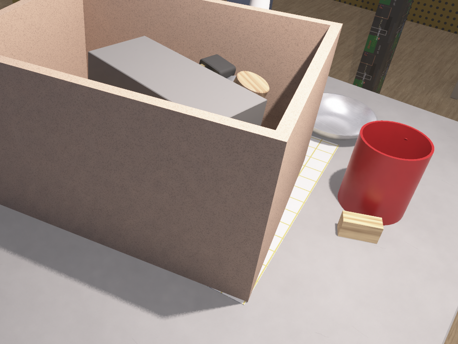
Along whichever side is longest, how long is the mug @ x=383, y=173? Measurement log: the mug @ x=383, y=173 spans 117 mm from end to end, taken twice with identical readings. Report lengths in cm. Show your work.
Actual size = 11.7 cm (your figure)
There's nothing to calculate: the length is 11.7 cm.
